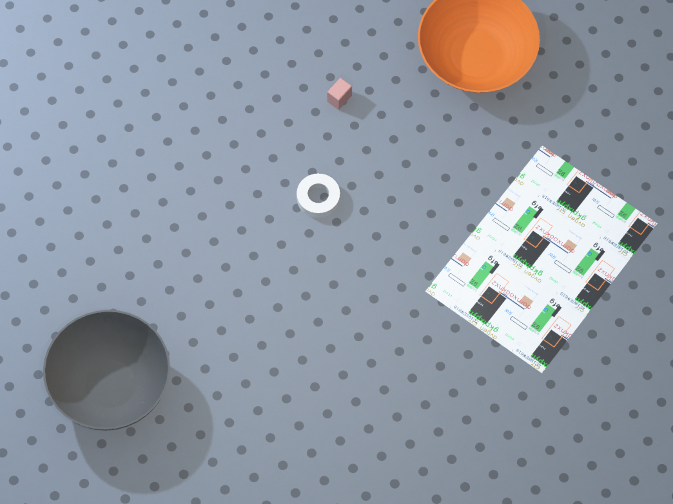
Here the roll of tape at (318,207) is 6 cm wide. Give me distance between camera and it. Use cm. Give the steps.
True size ≈ 6.0 cm (as stated)
Edges: (296, 196), (339, 196)
Size in the image = 339 - 296 = 43 px
Focal length ≈ 2220 px
Distance from the camera = focal length · true size / size in the image = 2220 · 6.0 / 43 = 309.8 cm
